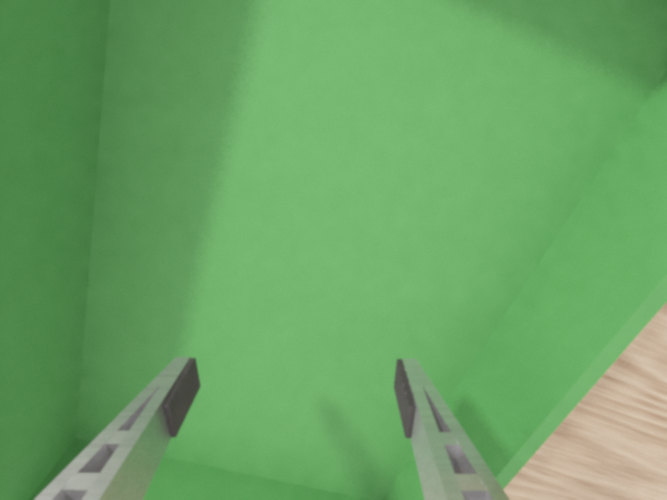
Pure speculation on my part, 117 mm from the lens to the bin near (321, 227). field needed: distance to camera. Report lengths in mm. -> 144
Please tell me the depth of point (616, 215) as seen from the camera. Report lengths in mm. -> 123
